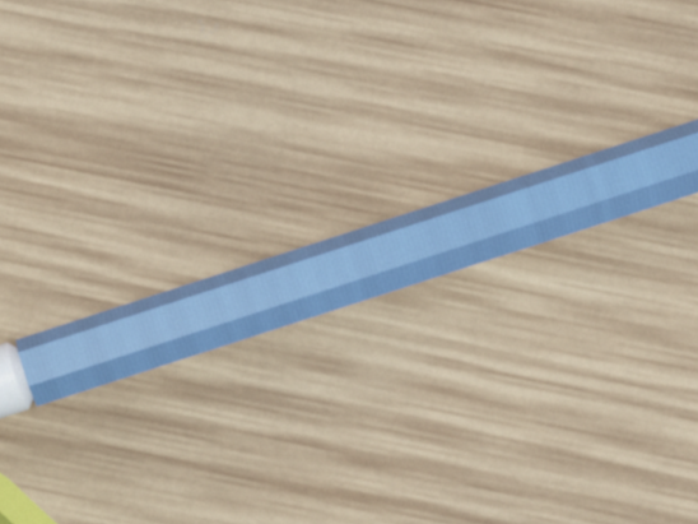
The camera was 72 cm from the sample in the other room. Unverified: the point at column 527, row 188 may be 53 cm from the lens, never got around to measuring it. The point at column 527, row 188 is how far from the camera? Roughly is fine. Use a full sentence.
The point at column 527, row 188 is at a depth of 44 cm.
